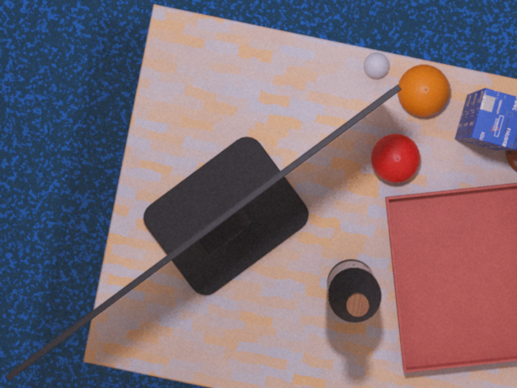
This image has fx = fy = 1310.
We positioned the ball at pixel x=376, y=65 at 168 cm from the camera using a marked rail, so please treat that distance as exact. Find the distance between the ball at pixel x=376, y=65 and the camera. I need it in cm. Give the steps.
Distance = 168.0 cm, as given
So the depth is 168.0 cm.
